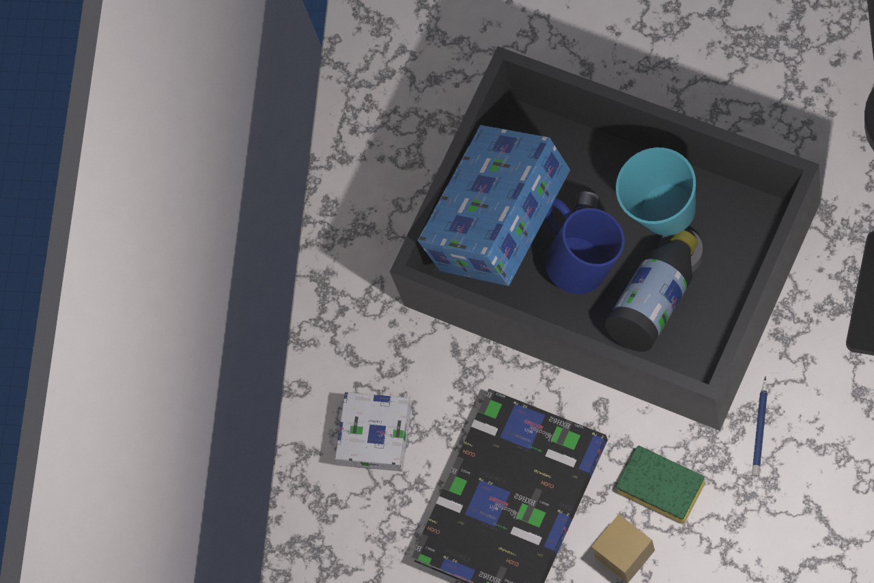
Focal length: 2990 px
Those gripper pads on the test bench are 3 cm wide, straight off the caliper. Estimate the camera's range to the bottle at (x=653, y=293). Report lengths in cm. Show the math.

Real size ≈ 5.8 cm
Edges: (633, 275), (677, 302)
Apparent size = √((677 − 633)² + (302 − 275)²) = 52 px
Distance from the camera = focal length × real size ÷ apparent size = 2990 × 5.8 ÷ 52 = 333.5 cm
